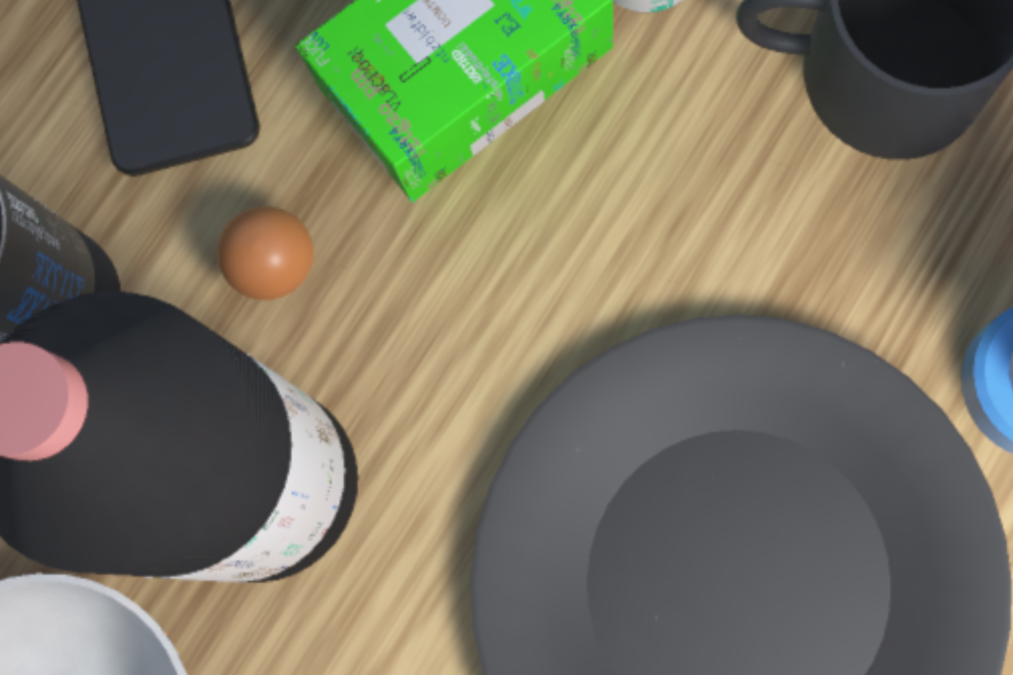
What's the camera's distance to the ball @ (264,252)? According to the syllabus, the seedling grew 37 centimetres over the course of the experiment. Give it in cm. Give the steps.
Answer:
True span ≈ 4.1 cm
Edge pixels: (218, 253), (312, 253)
Apparent span = 312 - 218 = 94 px
Focal length ≈ 1620 px
Depth = focal length × true span / apparent span = 1620 × 4.1 / 94 = 70.7 cm
